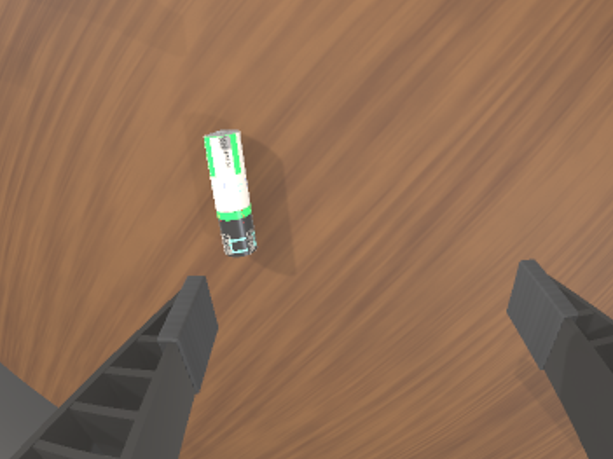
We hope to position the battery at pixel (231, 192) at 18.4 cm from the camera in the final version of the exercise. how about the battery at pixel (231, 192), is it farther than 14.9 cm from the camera yes
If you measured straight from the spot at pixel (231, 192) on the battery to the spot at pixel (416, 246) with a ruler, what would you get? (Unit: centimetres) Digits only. 10.8
